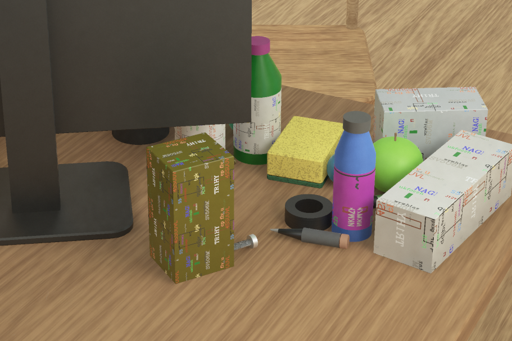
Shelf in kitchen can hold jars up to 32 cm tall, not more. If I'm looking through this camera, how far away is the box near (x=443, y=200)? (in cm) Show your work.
Physical size ≈ 9.6 cm
Edge pixels: (415, 168), (475, 230)
Apparent size = sqrt((475 - 415)^2 + (230 - 168)^2) = 86 px
Focal length ≈ 1230 px
Distance = focal length * physical size / apparent size = 1230 * 9.6 / 86 = 137.3 cm
